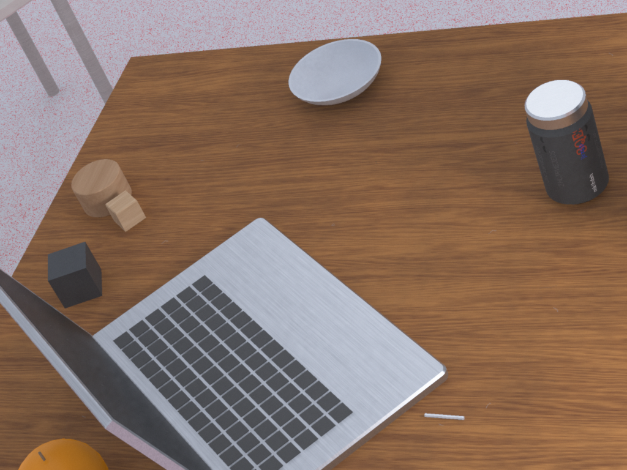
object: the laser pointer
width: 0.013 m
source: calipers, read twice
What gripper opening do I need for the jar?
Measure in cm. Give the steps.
Depth ≈ 136.8 cm
Opposite edges: (534, 150), (598, 134)
Span in pixels = √((598 − 534)² + (150 − 134)²) = 66 px
Focal length ≈ 1500 px
Actual span = depth × span in pixels / focal length = 136.8 × 66 / 1500 = 6.0 cm
